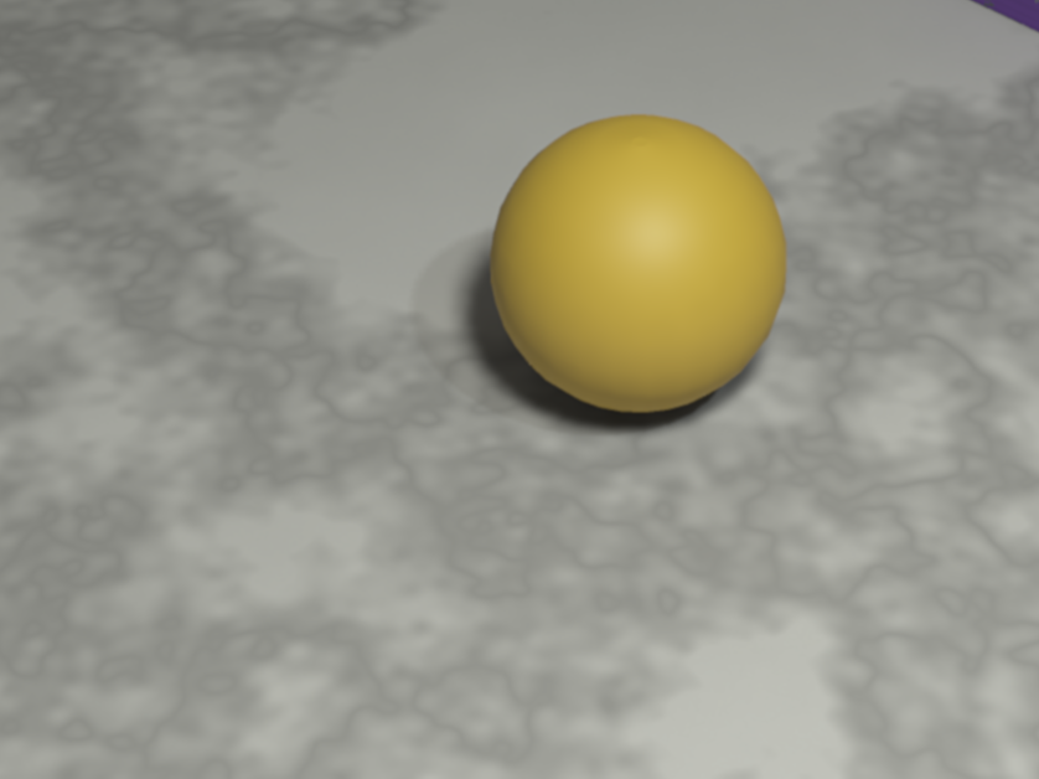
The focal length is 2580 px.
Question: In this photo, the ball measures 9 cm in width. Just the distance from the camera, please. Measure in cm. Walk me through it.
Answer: Real size = 9.0 cm, as given
Edges: (490, 262), (786, 262)
Size in the image = 786 - 490 = 296 px
Distance from the camera = focal length * real size / size in the image = 2580 * 9.0 / 296 = 78.4 cm
